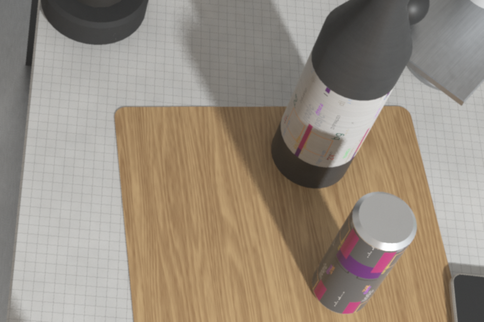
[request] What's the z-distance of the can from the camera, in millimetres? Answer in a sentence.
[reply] The depth is 946 mm.
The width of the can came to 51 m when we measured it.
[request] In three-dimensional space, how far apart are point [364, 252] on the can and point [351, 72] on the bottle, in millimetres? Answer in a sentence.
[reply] It comes to 145 mm.
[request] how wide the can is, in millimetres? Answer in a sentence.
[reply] 51 m can't be right. It looks like about 51 mm.
